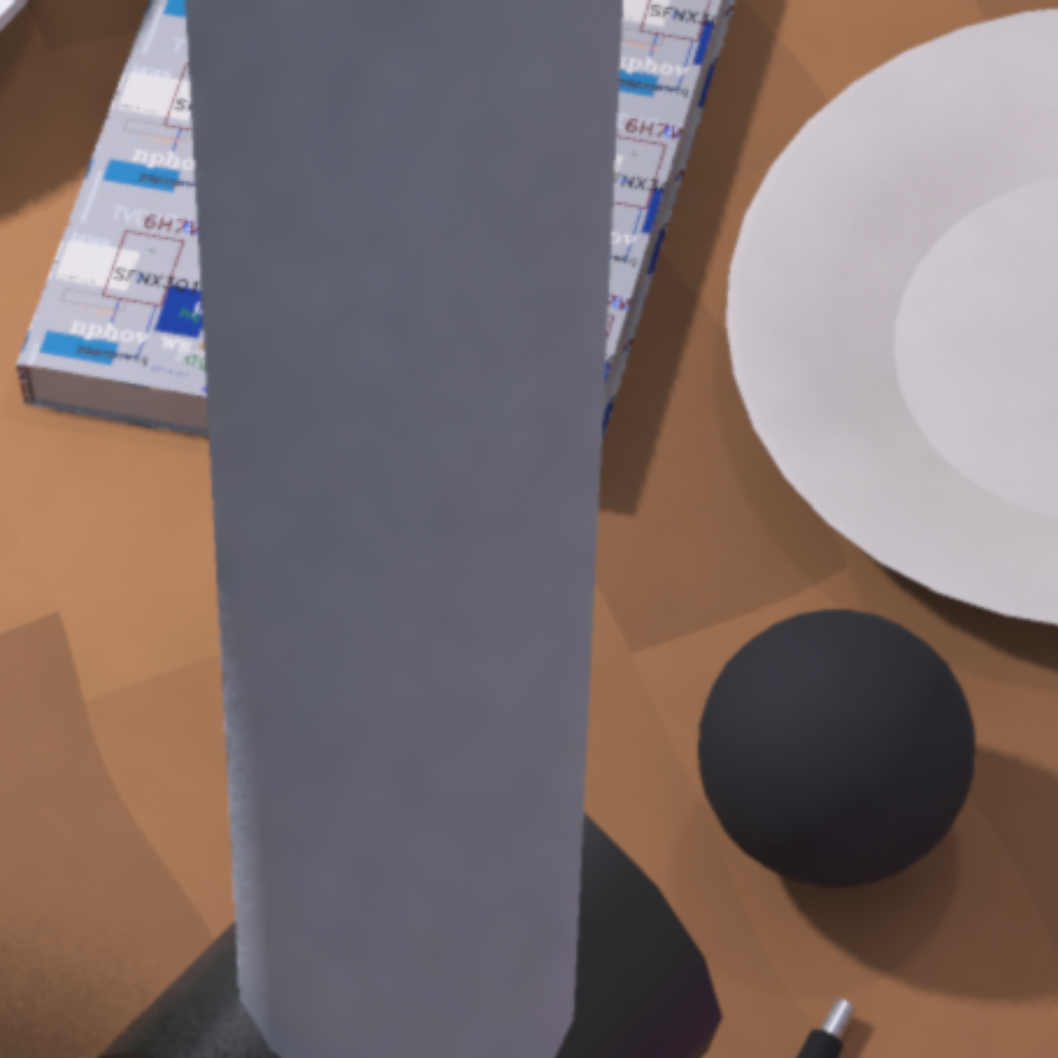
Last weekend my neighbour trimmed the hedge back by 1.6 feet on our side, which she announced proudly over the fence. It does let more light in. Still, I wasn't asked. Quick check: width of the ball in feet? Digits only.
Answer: 0.2
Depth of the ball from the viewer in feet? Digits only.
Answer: 4.7
